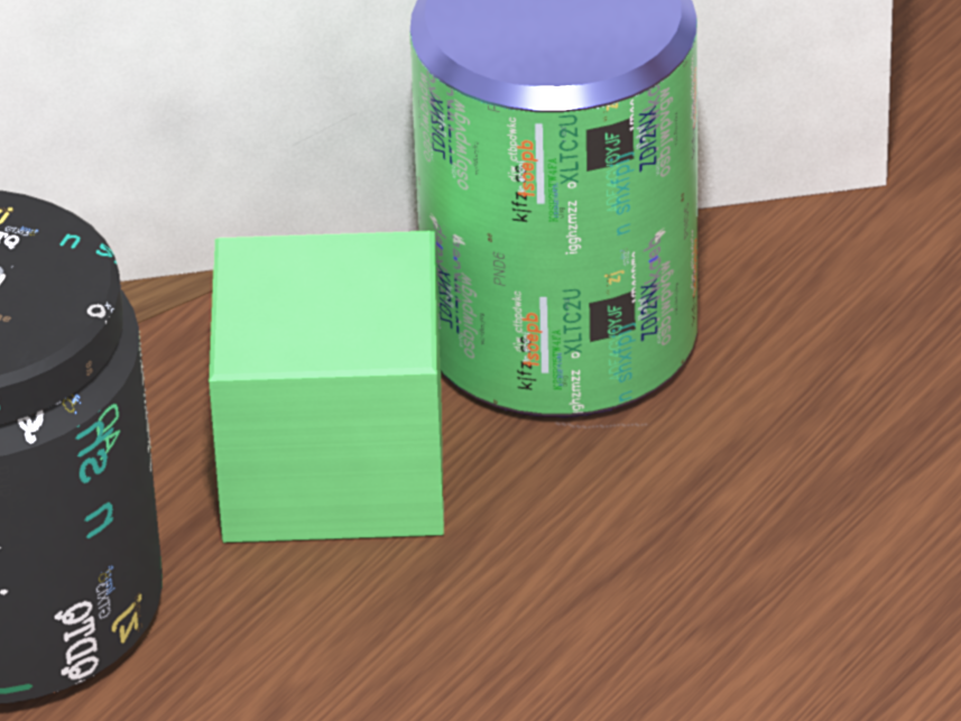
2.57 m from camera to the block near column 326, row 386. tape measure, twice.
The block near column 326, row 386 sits 2.57 m from the camera.
